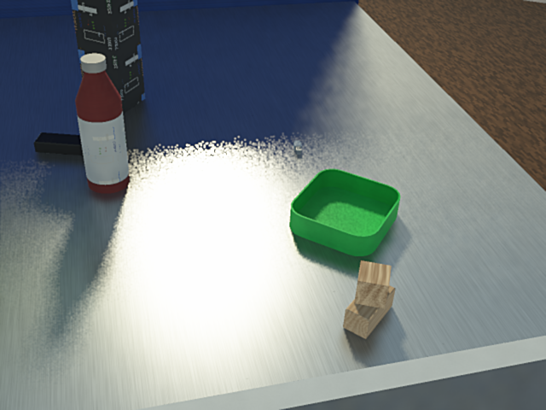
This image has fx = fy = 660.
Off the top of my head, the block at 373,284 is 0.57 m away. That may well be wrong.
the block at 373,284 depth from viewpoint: 0.693 m
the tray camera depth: 0.891 m
